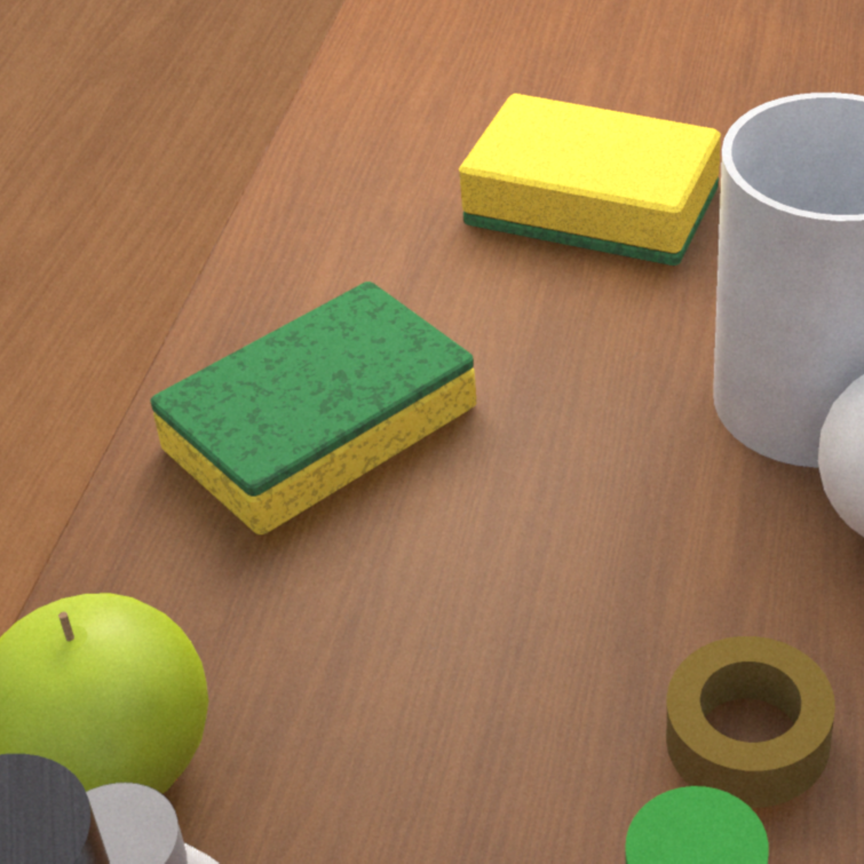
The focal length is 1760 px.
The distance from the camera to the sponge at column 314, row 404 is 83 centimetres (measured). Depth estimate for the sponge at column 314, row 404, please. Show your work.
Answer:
Distance from the camera ~ 83.0 cm (given)
There's nothing to calculate: the depth is 83.0 cm.
